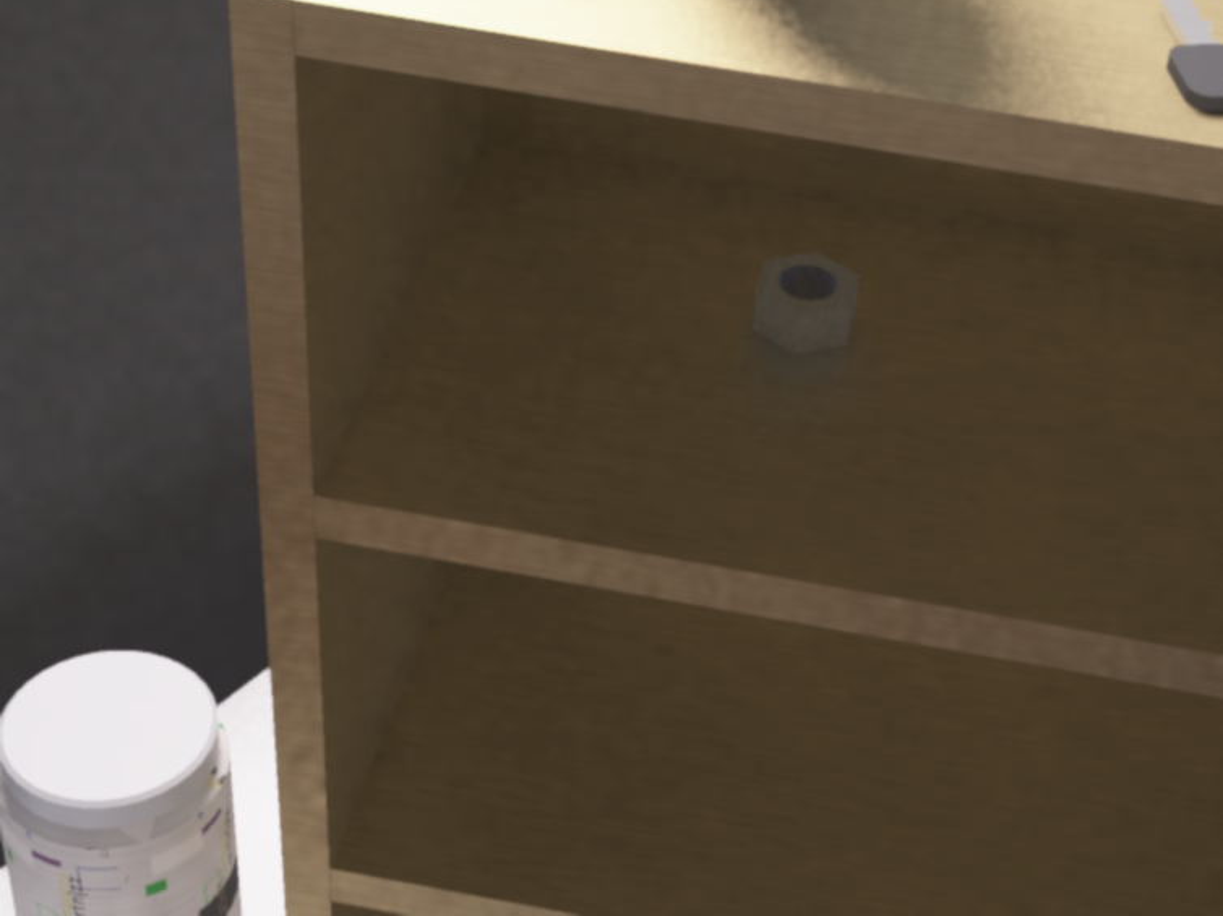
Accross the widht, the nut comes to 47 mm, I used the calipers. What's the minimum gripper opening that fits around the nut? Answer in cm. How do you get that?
Physical size = 4.7 cm (from the question)
There's nothing to calculate: the width is 4.7 cm.
